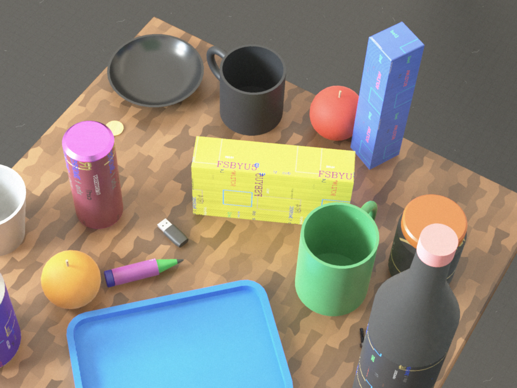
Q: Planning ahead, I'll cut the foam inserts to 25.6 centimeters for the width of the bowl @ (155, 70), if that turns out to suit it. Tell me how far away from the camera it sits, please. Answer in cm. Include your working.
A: Actual span ≈ 11.6 cm
Opposite edges: (107, 70), (203, 70)
Apparent span = 203 − 107 = 96 px
Focal length ≈ 1060 px
Distance from the camera = focal length × actual span ÷ apparent span = 1060 × 11.6 ÷ 96 = 128.1 cm
